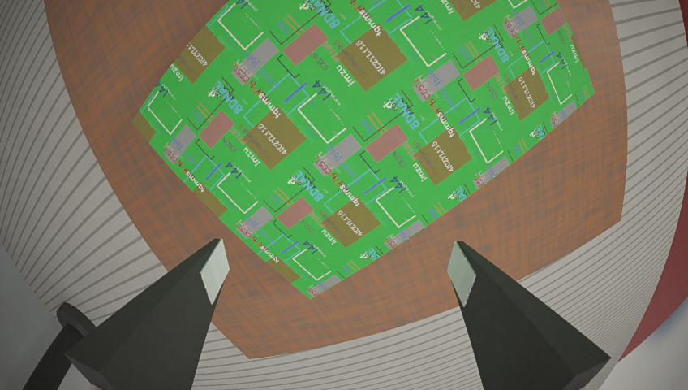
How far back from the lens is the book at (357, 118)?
13.3 cm or so.
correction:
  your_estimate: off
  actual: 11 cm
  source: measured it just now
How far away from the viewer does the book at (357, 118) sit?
Based on your figure, 11 cm.
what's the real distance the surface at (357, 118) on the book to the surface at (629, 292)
40.5 cm
